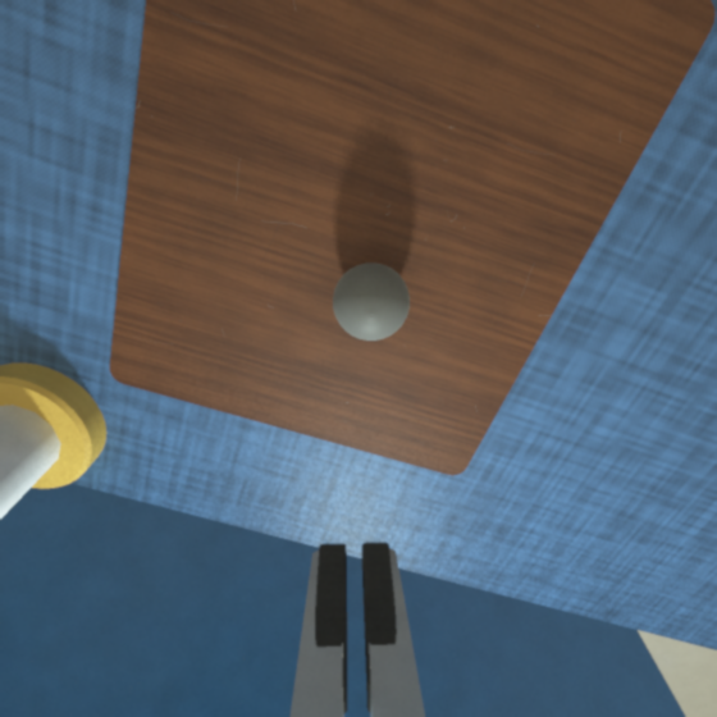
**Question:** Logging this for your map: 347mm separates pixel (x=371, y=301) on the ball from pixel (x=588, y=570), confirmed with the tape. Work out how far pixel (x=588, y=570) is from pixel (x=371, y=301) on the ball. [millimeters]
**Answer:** 347

